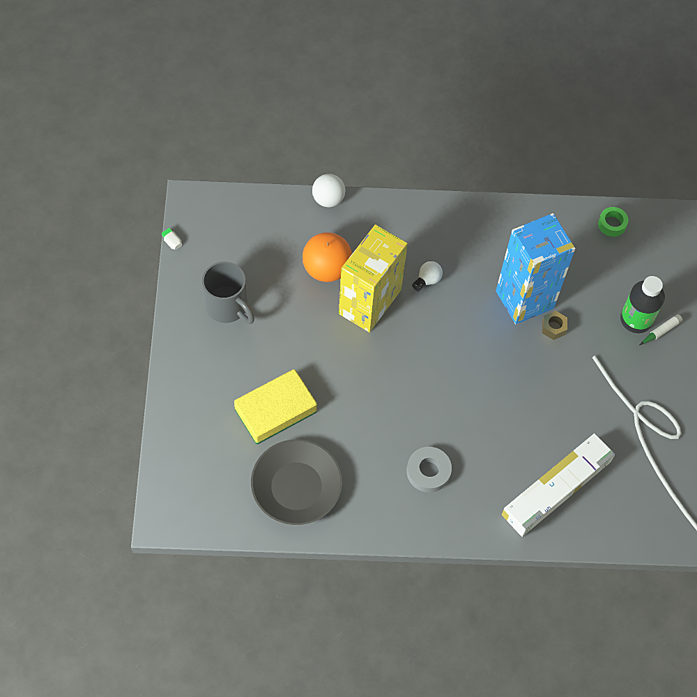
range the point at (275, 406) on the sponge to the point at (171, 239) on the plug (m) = 0.36
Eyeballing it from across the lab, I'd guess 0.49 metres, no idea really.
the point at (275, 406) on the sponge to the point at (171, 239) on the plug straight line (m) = 0.36
